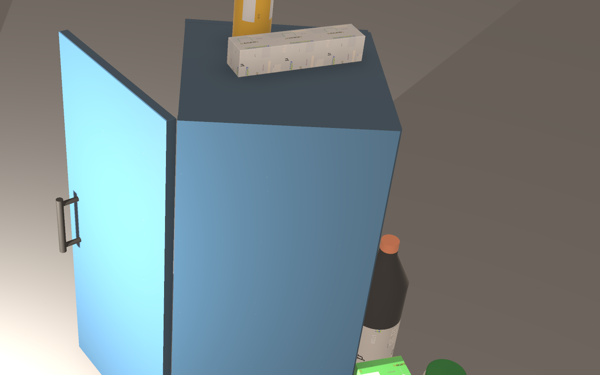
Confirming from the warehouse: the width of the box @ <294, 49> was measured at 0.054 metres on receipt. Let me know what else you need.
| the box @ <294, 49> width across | 0.054 metres |
